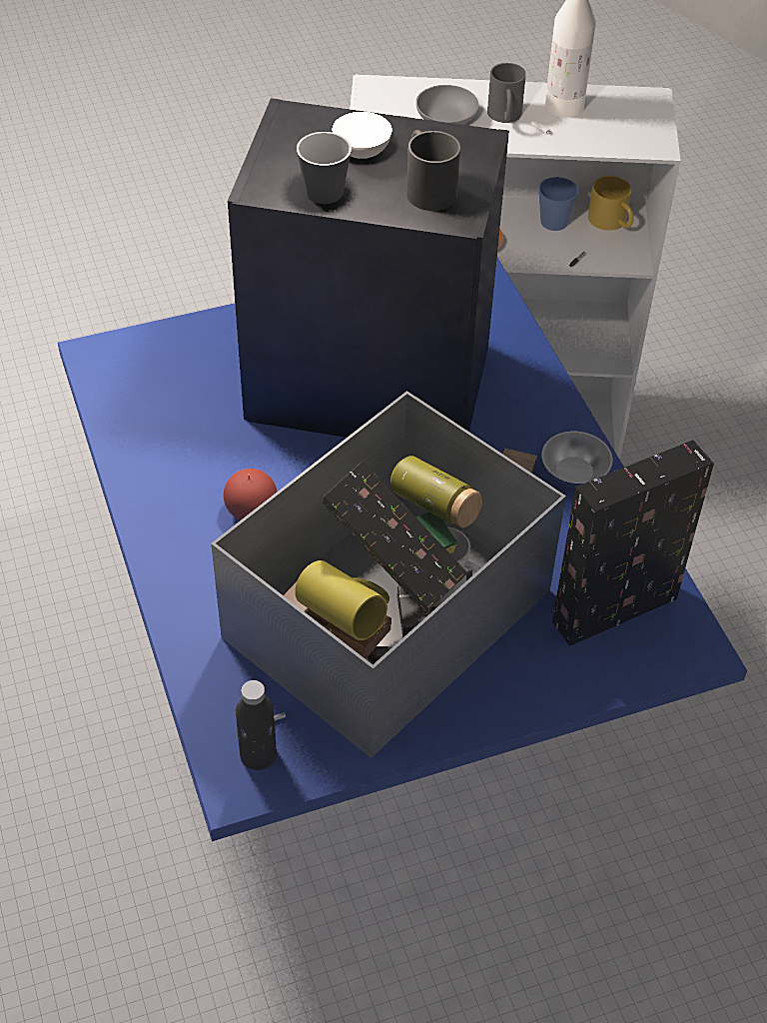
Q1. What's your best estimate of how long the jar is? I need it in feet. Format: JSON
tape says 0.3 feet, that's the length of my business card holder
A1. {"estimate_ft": 0.4}

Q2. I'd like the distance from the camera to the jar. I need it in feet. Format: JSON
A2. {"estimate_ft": 7.1}

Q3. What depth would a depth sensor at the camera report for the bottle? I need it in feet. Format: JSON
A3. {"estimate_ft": 6.7}

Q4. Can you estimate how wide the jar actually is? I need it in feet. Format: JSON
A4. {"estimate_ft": 0.2}

